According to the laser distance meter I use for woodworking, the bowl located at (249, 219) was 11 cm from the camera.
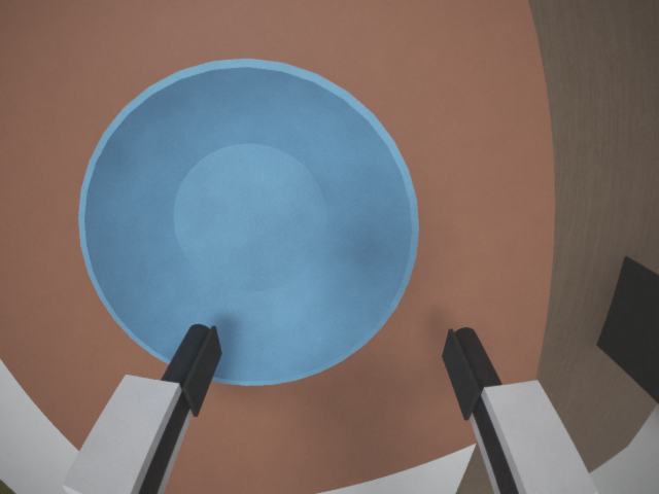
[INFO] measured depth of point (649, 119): 77.7 cm.
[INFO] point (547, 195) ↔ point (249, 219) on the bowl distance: 12.6 cm.
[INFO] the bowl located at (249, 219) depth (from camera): 11 cm.
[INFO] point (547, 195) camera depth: 12.6 cm.
